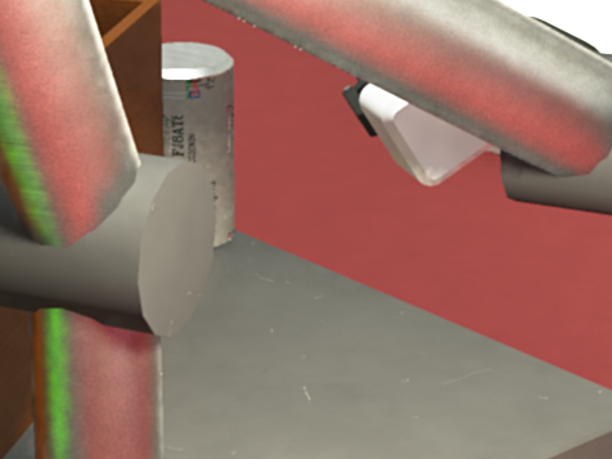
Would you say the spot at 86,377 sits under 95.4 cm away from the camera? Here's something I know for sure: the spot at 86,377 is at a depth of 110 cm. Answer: no
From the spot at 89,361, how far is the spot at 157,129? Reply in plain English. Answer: It comes to 42.4 cm.
